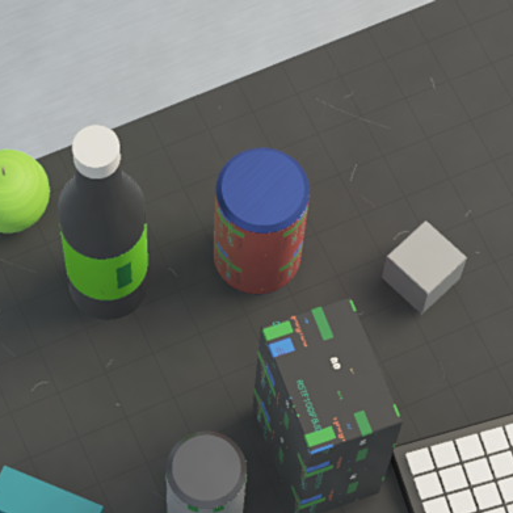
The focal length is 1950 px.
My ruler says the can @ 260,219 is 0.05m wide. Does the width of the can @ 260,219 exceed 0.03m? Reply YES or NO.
YES
